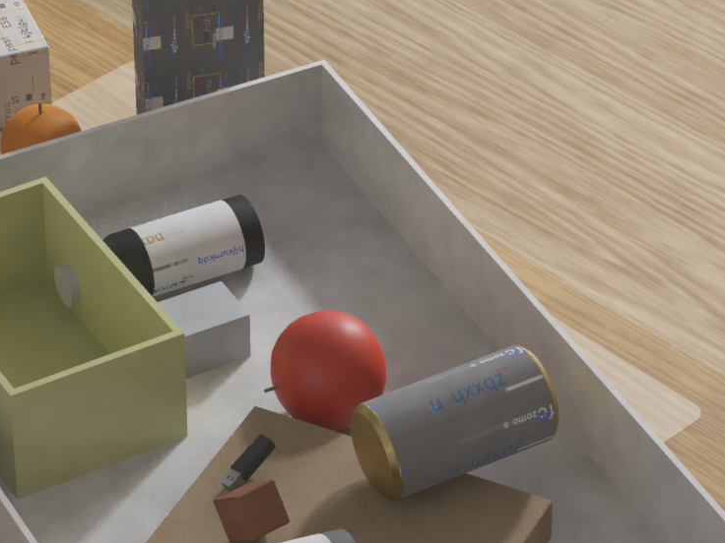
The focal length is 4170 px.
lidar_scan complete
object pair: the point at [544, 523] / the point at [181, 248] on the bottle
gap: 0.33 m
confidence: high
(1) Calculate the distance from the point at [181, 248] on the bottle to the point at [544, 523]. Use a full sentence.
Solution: Going straight from the point at [181, 248] on the bottle to the point at [544, 523] covers 0.33 m.
